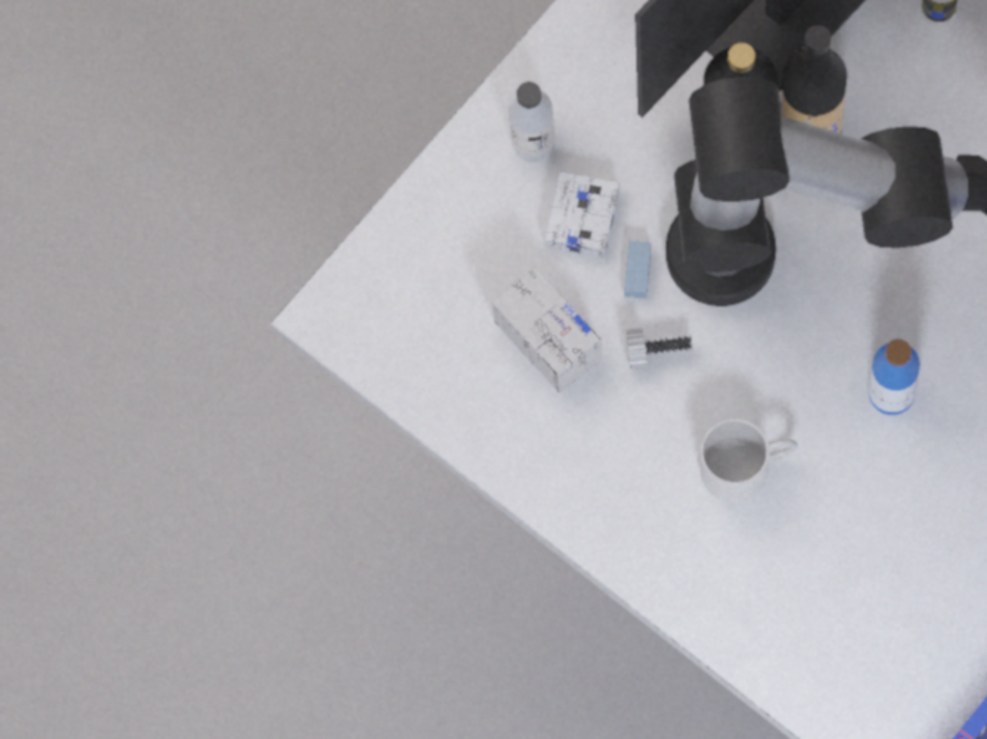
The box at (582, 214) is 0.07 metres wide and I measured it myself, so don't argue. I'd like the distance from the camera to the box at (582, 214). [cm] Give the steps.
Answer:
True size ~ 7.0 cm, as given
Edges: (553, 208), (610, 220)
Size in the image = sqrt((610 - 553)**2 + (220 - 208)**2) = 58 px
Focal length ~ 4090 px
Distance from the camera = focal length * true size / size in the image = 4090 * 7.0 / 58 = 493.6 cm
